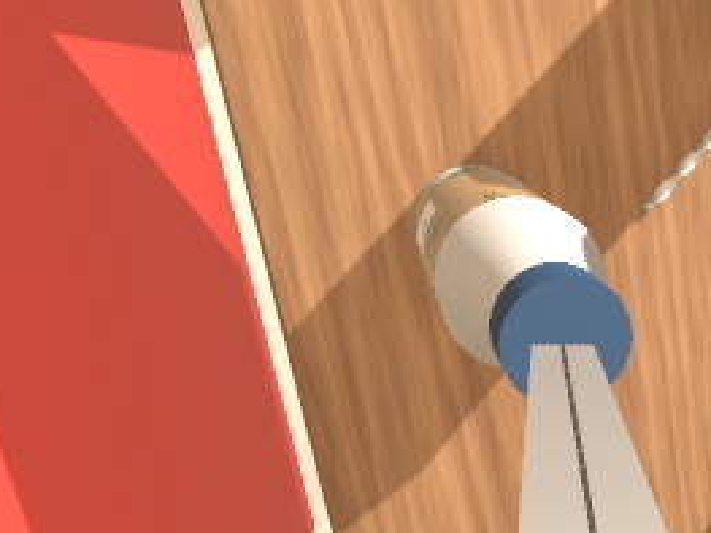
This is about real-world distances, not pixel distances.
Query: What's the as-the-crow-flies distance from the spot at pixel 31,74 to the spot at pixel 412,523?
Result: My estimate is 0.43 m.
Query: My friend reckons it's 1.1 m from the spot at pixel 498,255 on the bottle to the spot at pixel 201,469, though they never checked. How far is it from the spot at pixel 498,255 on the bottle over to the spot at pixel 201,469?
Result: Somewhere around 0.65 m.
